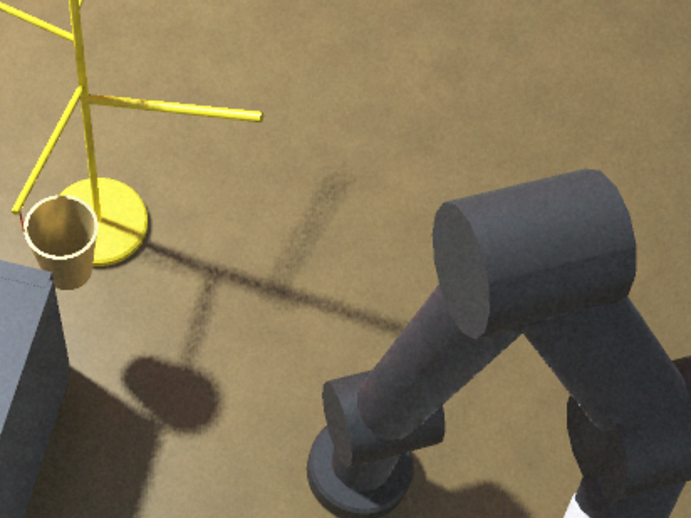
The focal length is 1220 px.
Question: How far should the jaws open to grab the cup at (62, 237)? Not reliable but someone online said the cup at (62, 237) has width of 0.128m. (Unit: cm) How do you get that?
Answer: Distance ≈ 117.3 cm
Opposite edges: (27, 242), (94, 242)
Apparent span = 94 − 27 = 67 px
Real span = distance × apparent span ÷ focal length = 117.3 × 67 ÷ 1220 = 6.4 cm
